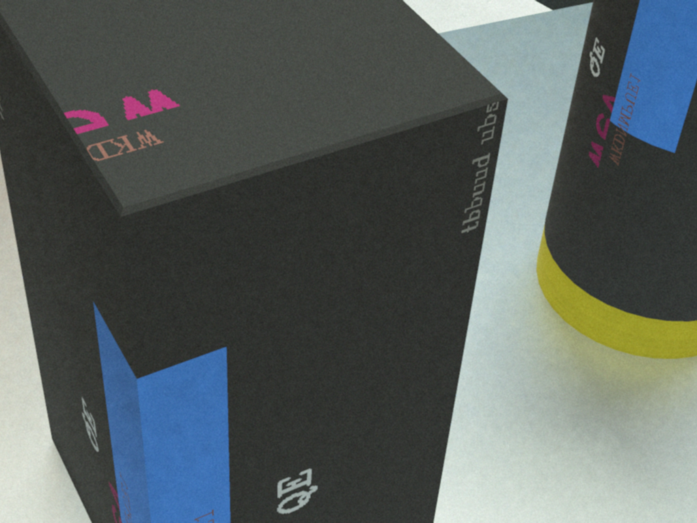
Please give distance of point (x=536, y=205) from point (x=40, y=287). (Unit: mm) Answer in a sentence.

It's about 182 mm.

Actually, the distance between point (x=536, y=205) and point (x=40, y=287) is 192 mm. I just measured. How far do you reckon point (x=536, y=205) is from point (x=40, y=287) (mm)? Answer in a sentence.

The answer is 192 mm.

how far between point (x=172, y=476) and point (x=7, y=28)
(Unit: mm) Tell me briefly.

86 mm

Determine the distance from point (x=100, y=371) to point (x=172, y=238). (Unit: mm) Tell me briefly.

Straight line: 54 mm.

